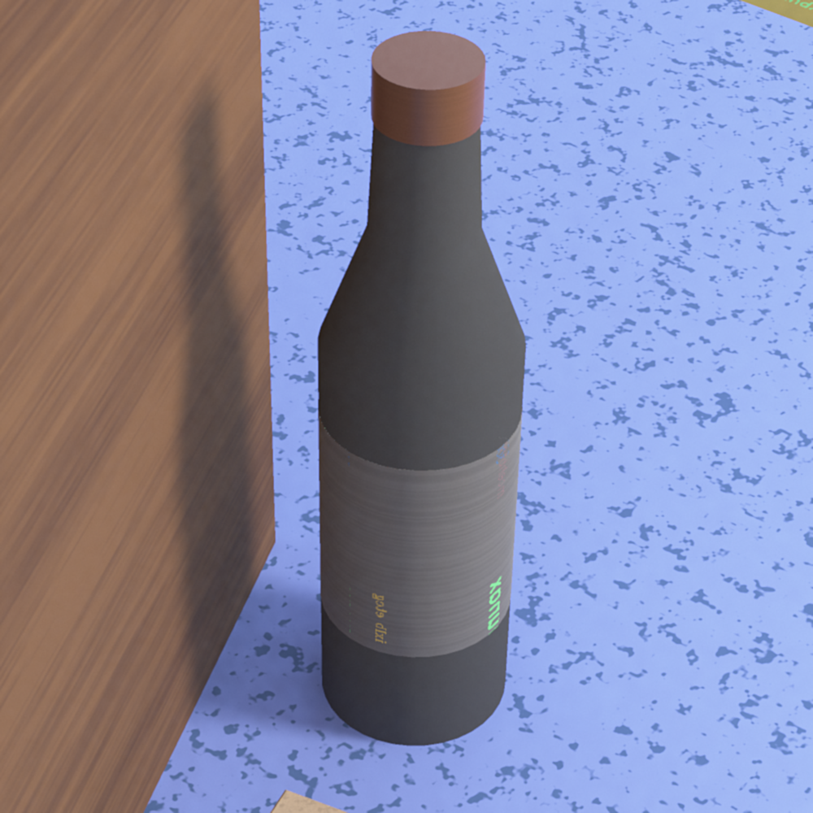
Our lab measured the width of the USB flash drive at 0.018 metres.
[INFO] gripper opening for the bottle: 0.059 metres.
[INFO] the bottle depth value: 0.627 metres.
